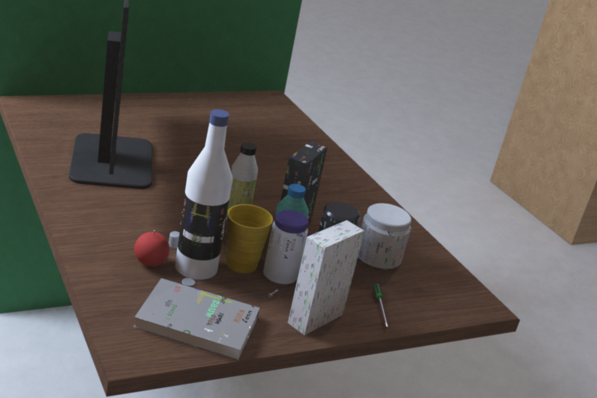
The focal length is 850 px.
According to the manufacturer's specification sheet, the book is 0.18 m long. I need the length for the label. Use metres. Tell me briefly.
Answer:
Using the given value, 0.18 m.
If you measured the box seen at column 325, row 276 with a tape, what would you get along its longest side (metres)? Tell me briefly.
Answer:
It's 0.19 m long.
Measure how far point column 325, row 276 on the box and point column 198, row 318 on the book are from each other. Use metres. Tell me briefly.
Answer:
0.22 m
